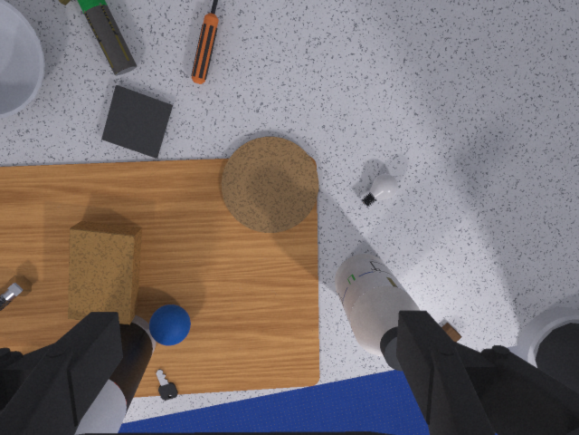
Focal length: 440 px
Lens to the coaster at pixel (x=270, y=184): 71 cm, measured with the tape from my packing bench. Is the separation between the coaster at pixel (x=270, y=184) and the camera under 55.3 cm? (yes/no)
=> no
